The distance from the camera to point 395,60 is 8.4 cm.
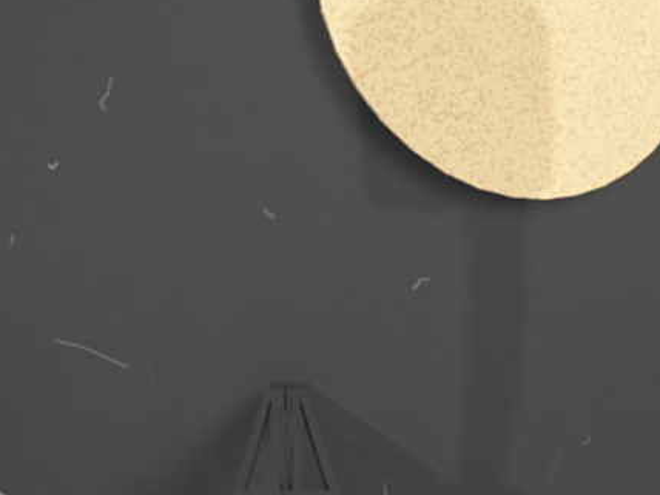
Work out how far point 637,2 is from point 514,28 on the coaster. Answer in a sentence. A string stretched from point 514,28 on the coaster to point 637,2 would measure 3.1 cm.
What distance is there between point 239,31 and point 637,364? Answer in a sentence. A straight line from point 239,31 to point 637,364 would be 12.5 cm long.
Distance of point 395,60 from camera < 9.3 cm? yes
